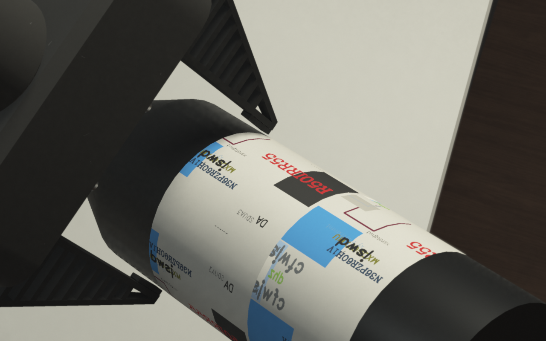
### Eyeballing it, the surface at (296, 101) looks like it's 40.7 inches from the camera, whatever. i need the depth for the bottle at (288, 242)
Along the camera's viewing axis, the bottle at (288, 242) is 23.2 inches out.

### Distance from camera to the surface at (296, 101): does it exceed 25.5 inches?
yep

